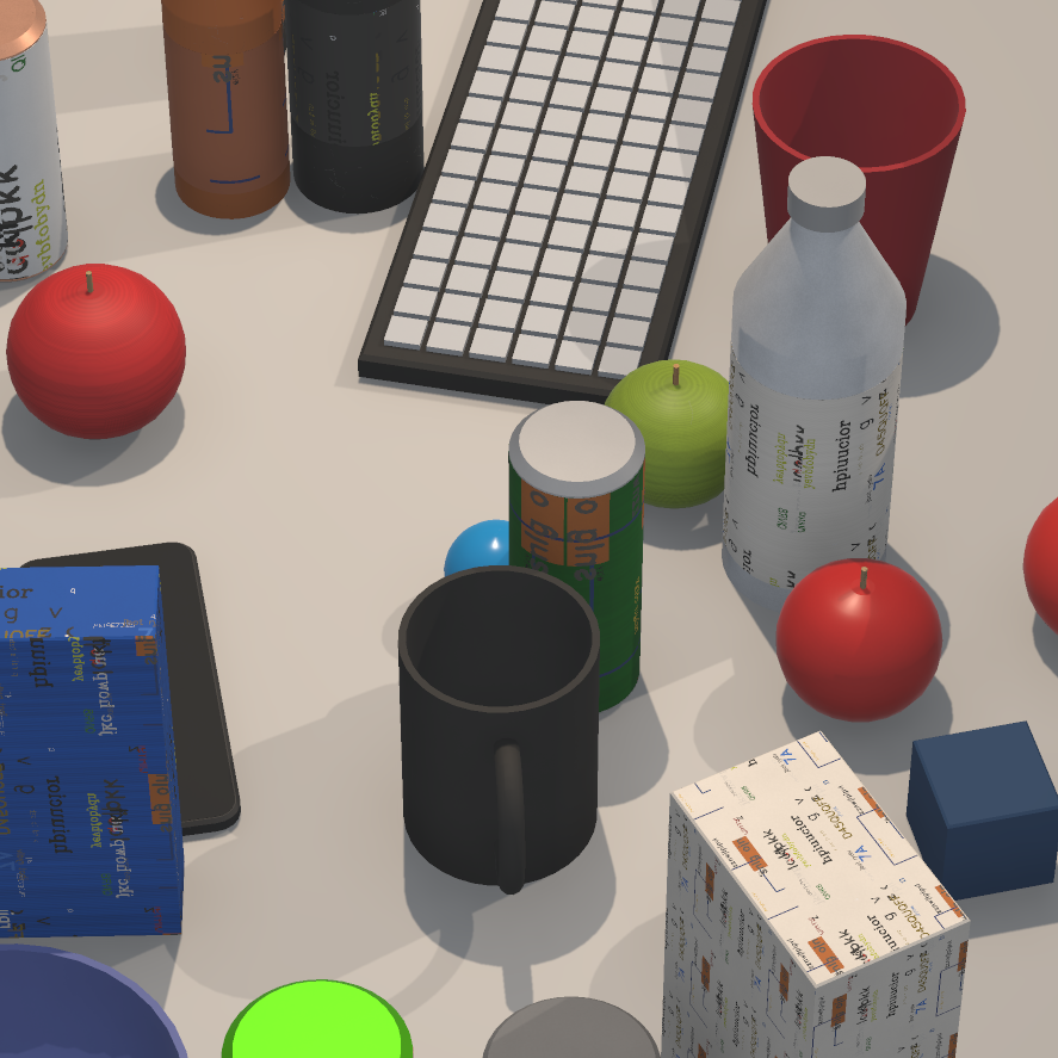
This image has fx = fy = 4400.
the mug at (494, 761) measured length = 0.13 m
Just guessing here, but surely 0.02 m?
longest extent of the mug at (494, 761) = 0.13 m
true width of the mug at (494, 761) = 0.08 m
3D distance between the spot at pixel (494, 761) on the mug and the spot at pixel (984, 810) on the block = 0.19 m
